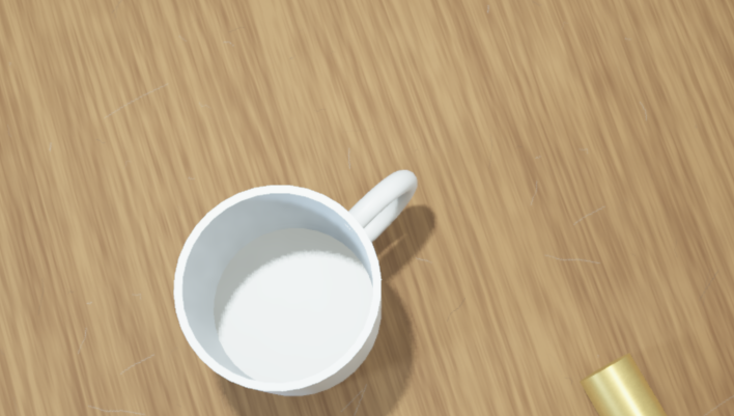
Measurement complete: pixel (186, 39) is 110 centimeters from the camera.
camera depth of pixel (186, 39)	110 centimeters
